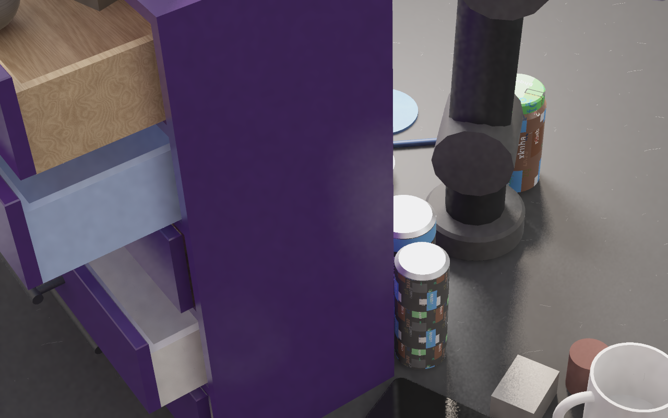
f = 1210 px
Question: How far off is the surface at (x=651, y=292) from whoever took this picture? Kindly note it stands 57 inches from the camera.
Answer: 57 inches

